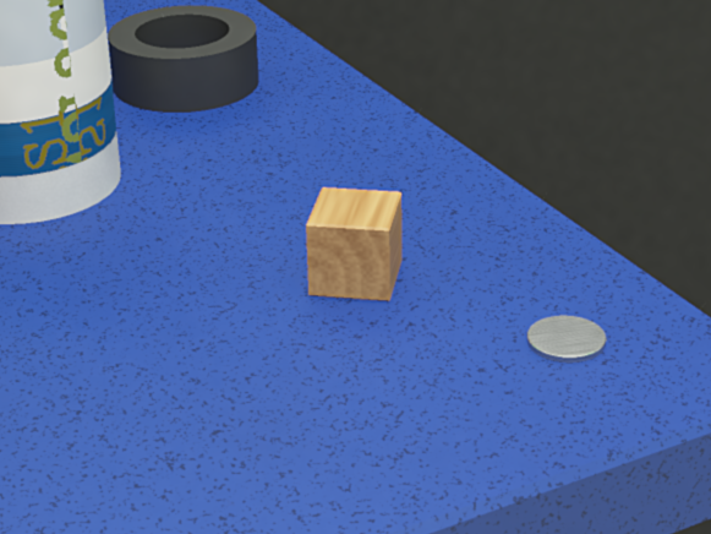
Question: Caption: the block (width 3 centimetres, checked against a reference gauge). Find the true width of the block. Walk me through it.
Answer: Actual size ≈ 3.0 cm (your figure)
So the width is 3.0 cm.
